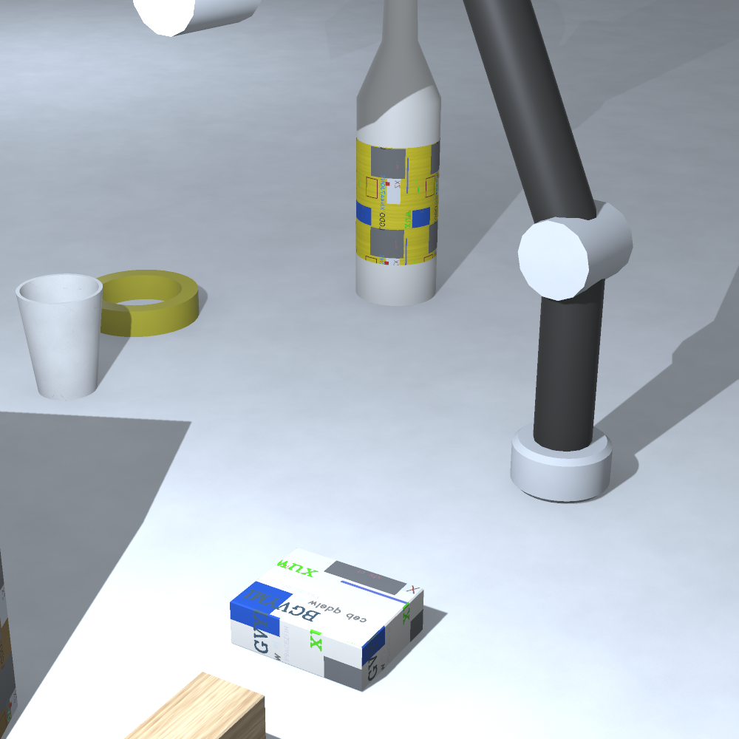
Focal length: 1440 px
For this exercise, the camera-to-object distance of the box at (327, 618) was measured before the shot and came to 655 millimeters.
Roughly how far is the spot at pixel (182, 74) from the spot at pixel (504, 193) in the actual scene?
Straight line: 593 millimeters.

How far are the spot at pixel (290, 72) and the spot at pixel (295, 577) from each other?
I get 1181 millimeters.

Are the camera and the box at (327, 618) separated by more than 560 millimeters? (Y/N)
Y

